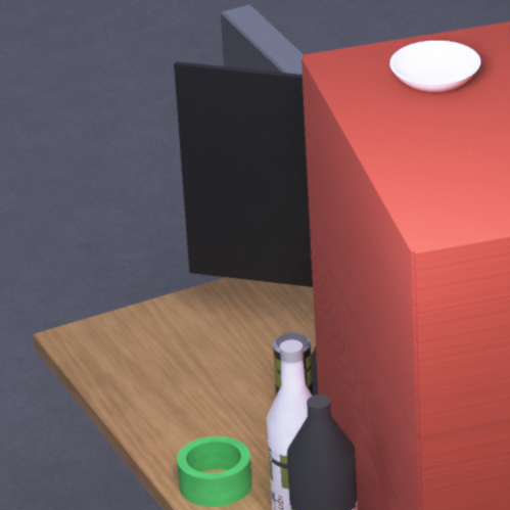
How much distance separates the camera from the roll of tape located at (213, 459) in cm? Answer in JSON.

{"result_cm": 459}

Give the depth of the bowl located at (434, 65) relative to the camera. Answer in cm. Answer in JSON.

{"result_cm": 425}

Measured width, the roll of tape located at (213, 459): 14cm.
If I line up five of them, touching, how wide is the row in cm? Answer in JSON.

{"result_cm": 70}

